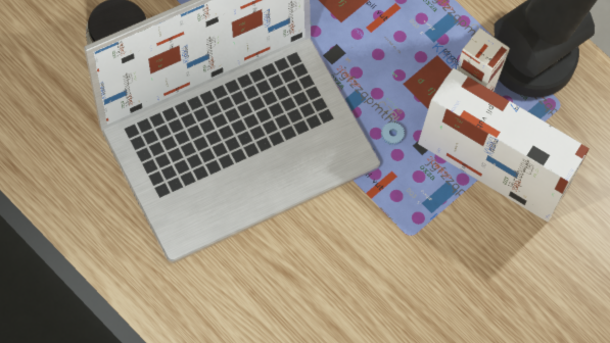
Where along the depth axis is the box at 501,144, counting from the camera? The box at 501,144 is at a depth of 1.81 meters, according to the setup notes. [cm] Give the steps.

Depth ≈ 181.0 cm (given)
Answer: 181.0 cm
